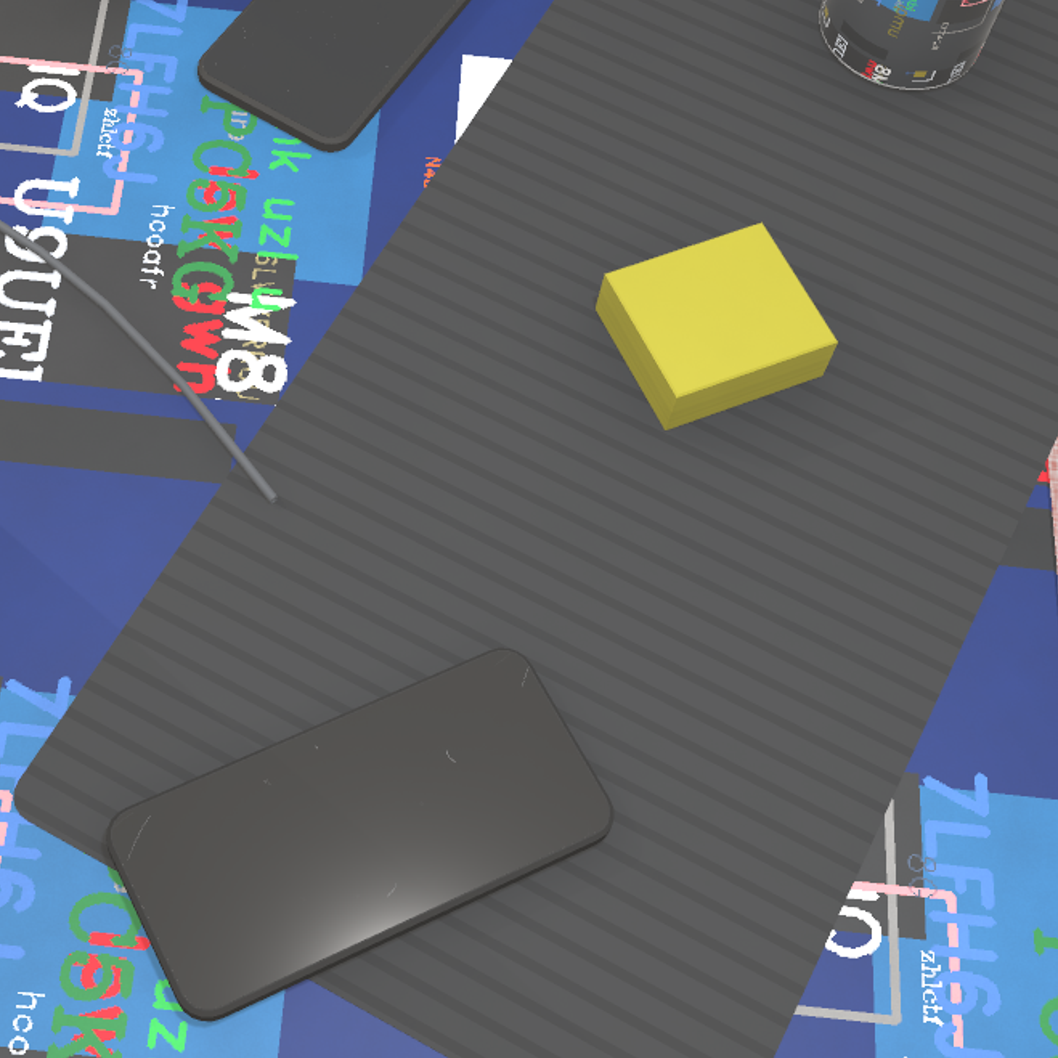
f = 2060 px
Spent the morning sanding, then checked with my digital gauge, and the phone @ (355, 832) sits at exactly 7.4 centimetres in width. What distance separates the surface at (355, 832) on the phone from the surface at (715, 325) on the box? 23 centimetres
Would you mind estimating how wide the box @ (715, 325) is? 7 centimetres
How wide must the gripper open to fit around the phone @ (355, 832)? 7.4 centimetres
